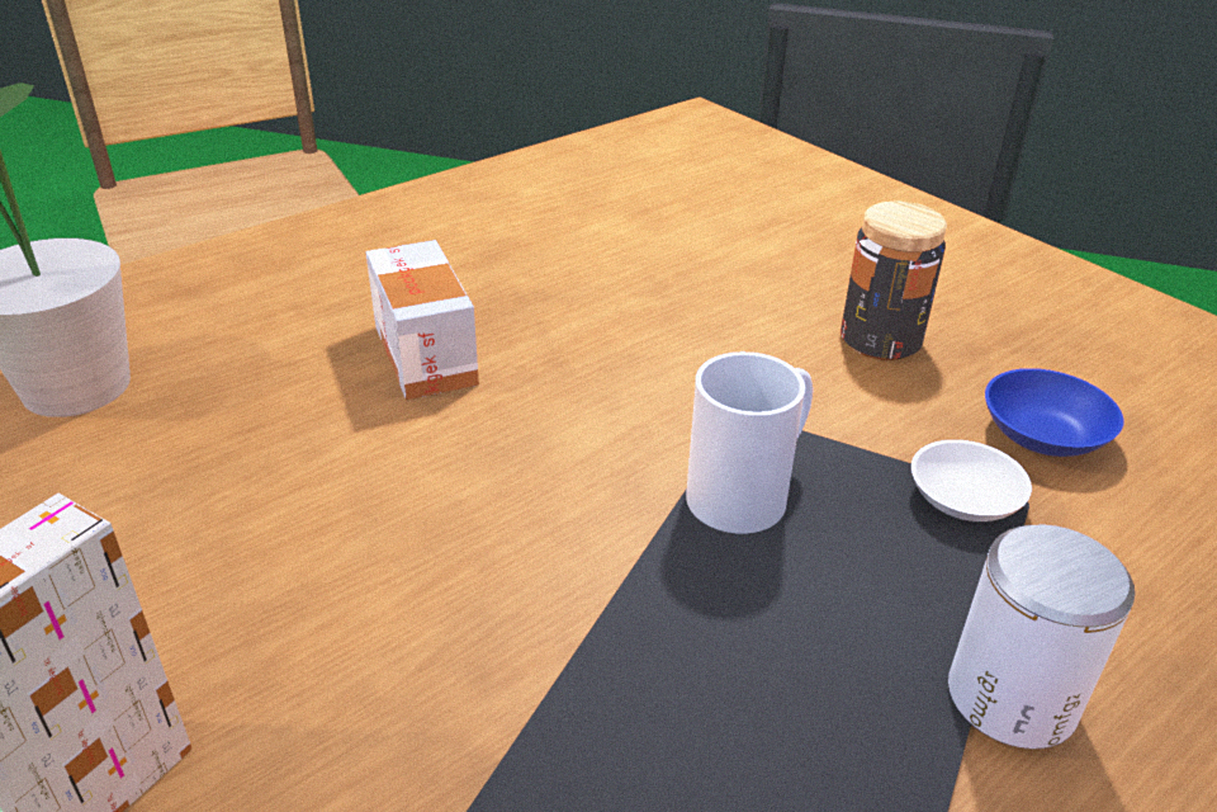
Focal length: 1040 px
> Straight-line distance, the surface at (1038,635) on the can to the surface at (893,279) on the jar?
~0.39 metres
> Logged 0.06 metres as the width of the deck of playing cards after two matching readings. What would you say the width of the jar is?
About 0.069 metres.
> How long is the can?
0.125 metres end to end.
